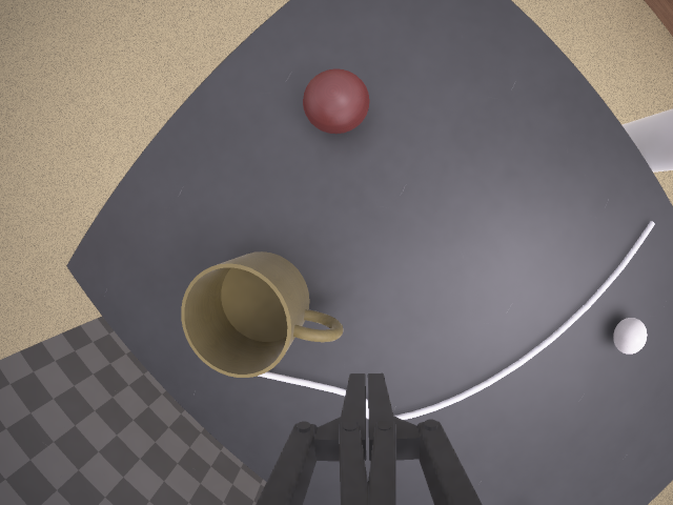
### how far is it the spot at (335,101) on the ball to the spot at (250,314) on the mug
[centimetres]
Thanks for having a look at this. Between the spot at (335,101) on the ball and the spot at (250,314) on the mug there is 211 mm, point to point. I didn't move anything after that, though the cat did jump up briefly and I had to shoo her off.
21.1

